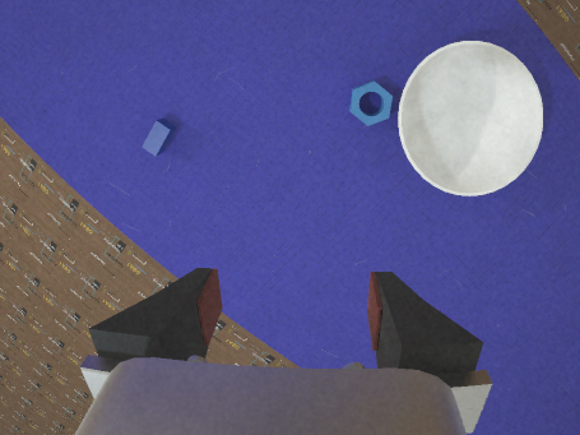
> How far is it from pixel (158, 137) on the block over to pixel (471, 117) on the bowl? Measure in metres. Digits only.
0.329
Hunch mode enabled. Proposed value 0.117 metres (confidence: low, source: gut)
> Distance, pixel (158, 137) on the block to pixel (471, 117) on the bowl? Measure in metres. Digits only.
0.329
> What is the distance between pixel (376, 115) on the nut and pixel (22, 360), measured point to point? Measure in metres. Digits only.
2.041
